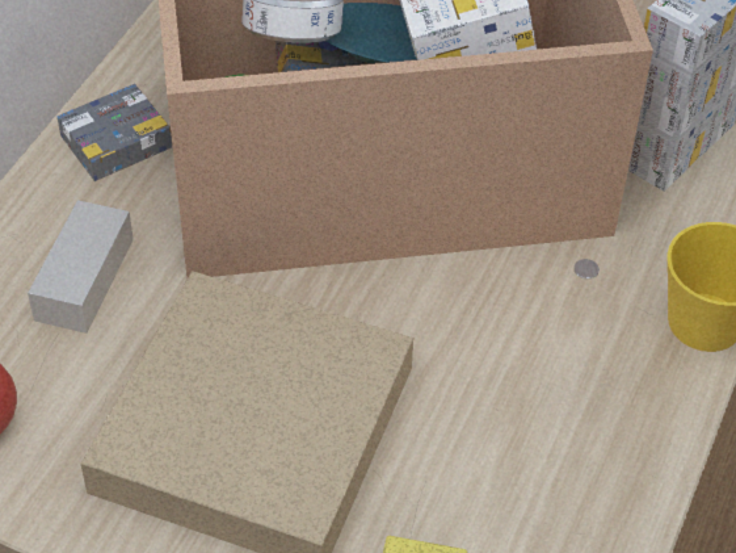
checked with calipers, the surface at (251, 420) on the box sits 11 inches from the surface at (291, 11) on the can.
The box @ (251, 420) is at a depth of 39 inches.
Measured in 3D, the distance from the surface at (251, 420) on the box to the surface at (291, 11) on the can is 11 inches.
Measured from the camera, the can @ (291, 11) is 41 inches away.
